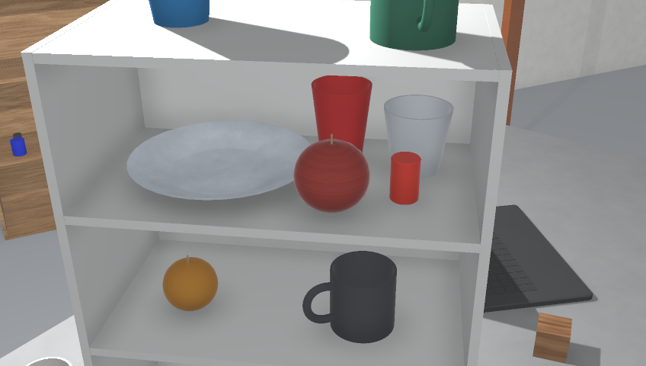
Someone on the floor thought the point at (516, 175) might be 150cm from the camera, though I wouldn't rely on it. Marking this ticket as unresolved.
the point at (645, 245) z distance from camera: 138.1cm
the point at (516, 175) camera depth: 164.7cm
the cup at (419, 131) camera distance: 79.3cm
